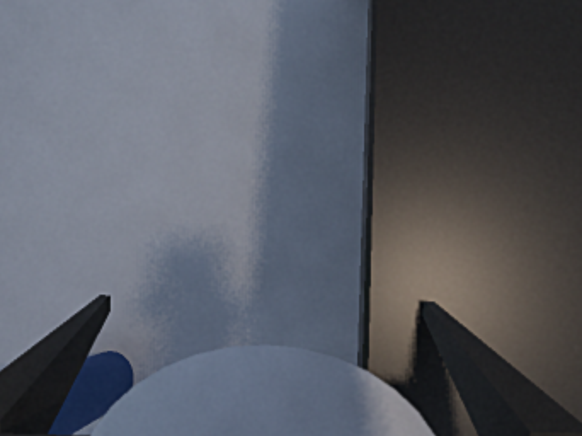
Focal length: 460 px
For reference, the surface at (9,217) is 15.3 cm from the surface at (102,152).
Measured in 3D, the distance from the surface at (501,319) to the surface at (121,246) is 55.7 cm.
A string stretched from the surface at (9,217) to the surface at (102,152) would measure 15.3 cm.
